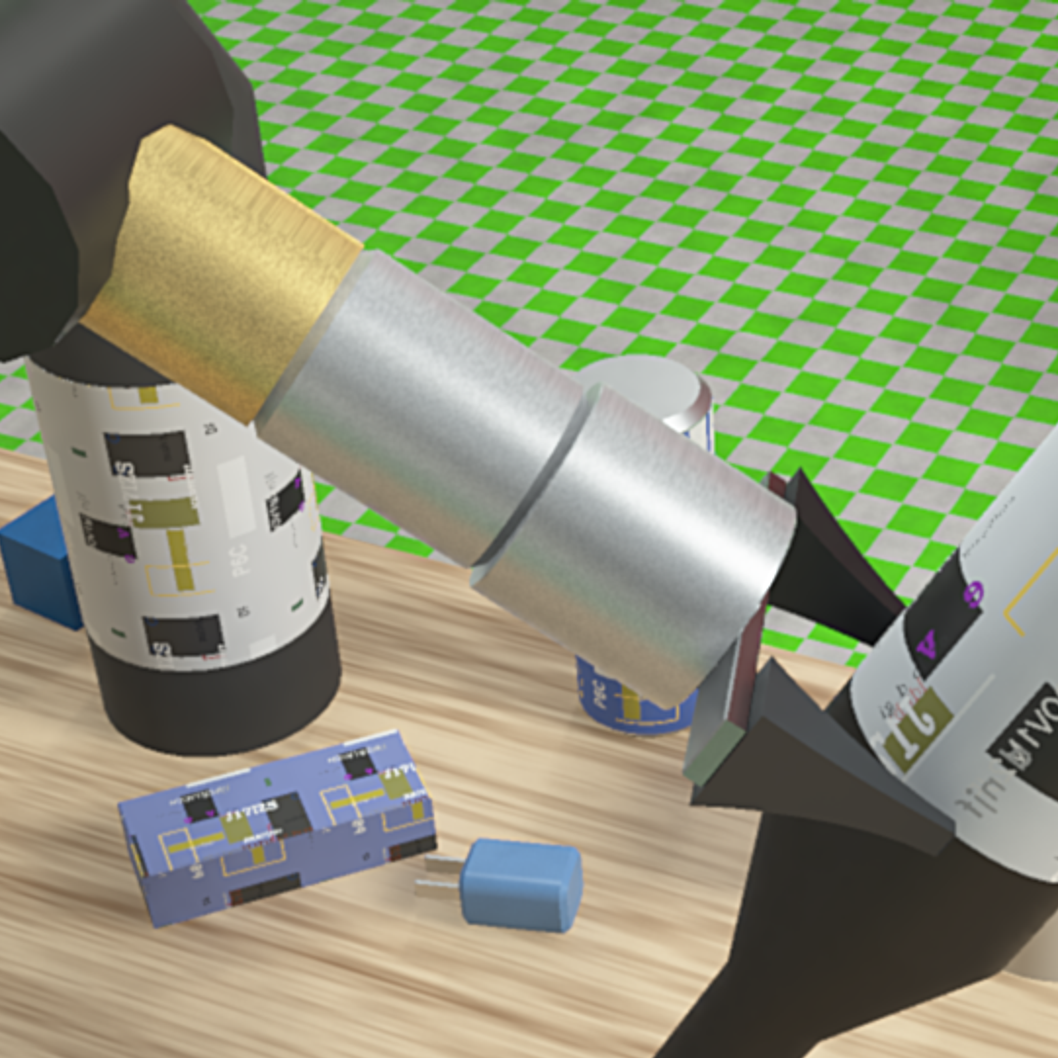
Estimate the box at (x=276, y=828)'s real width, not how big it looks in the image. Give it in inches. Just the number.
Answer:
1.8
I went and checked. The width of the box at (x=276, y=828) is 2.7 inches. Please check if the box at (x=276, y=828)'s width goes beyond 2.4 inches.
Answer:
Yes.
